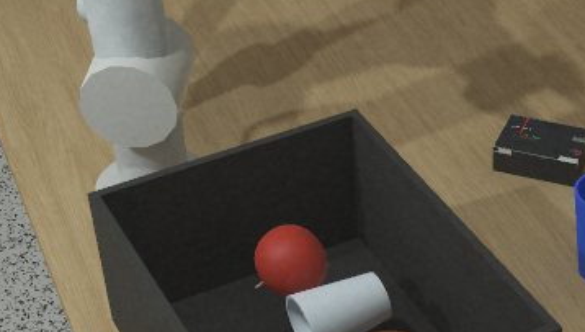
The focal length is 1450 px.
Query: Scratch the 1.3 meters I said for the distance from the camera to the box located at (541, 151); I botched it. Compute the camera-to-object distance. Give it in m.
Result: 1.7 meters.
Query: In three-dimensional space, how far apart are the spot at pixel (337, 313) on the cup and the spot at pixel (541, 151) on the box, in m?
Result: 0.42 meters.
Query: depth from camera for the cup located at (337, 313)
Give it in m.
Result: 1.41 meters.
